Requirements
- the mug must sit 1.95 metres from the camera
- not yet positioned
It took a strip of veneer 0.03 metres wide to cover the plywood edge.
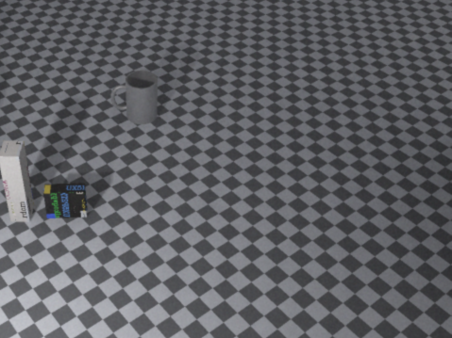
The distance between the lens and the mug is 1.51 metres.
